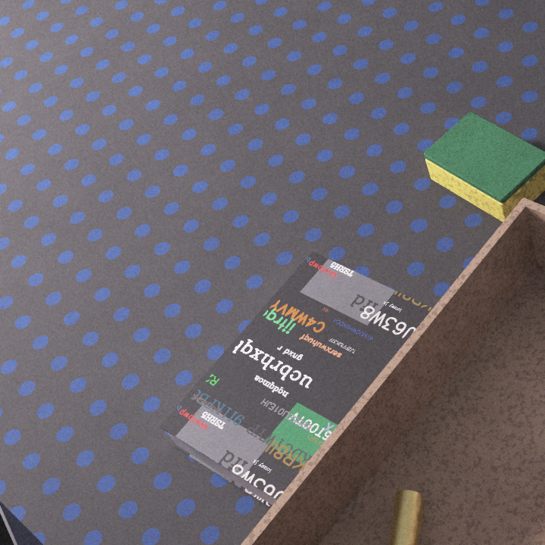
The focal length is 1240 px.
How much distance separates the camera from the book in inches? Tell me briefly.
It's roughly 37.4 inches from the lens.

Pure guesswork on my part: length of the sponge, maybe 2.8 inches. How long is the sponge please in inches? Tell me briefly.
Looks like 3.9 inches.

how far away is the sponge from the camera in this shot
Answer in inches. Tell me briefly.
Maybe 40.8 inches.

